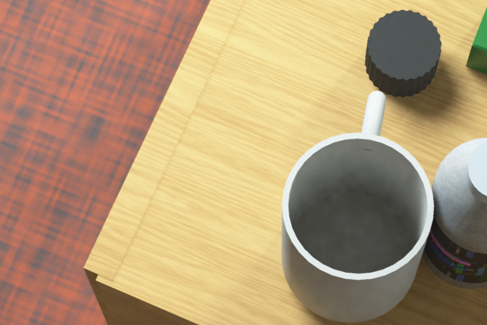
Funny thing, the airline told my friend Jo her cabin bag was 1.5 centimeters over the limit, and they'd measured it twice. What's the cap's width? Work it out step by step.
Depth ≈ 107.4 cm
Opposite edges: (366, 44), (437, 62)
Size in the image = √((437 − 366)² + (62 − 44)²) = 73 px
Focal length ≈ 1950 px
Real size = depth × size in the image ÷ focal length = 107.4 × 73 ÷ 1950 = 4.0 cm
